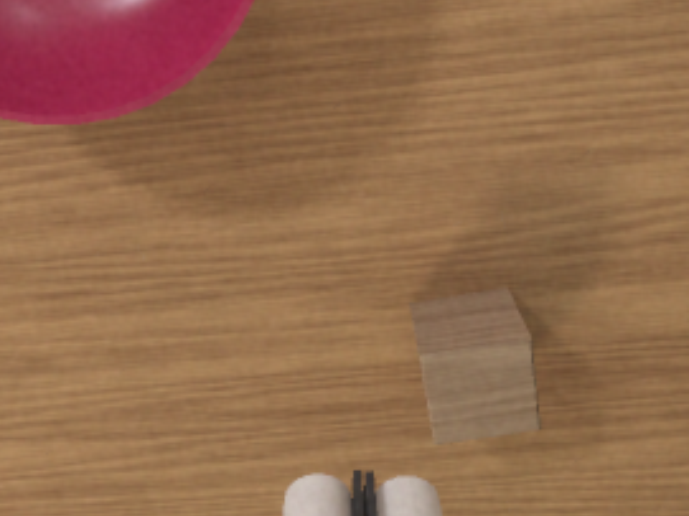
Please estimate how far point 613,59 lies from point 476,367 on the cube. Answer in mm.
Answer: 134 mm
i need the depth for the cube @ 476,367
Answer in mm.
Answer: 275 mm
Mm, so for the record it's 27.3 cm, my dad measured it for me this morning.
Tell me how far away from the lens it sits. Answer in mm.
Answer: 273 mm
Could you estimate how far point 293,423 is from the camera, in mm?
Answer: 339 mm
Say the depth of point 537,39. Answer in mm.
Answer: 261 mm
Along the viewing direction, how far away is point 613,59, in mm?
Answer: 265 mm
